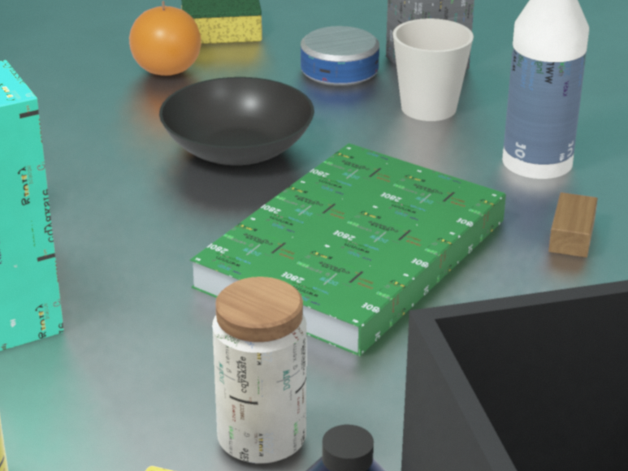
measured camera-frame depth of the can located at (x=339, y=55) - 143.9 cm
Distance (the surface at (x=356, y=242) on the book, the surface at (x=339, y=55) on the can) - 35.3 cm
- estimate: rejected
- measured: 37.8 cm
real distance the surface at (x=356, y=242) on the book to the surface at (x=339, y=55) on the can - 37.8 cm
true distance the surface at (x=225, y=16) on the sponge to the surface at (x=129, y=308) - 55.7 cm
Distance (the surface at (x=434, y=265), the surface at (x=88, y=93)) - 52.5 cm
